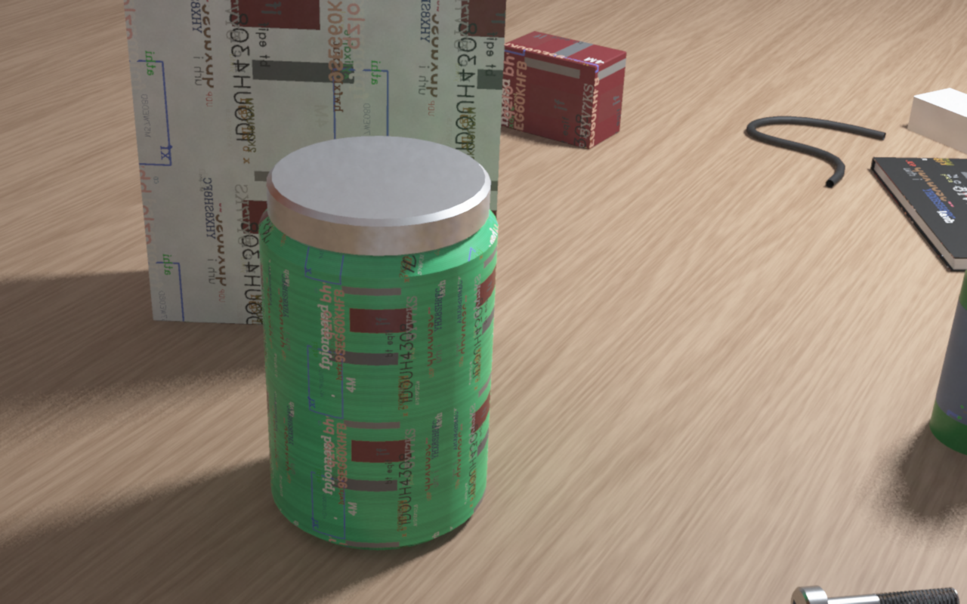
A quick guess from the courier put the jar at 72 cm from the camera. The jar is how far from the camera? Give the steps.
Real size ≈ 16.1 cm
Edges: (363, 549), (382, 136)
Size in the image = √((382 − 363)² + (549 − 136)²) = 413 px
Focal length ≈ 1320 px
Depth = focal length × real size ÷ size in the image = 1320 × 16.1 ÷ 413 = 51.5 cm
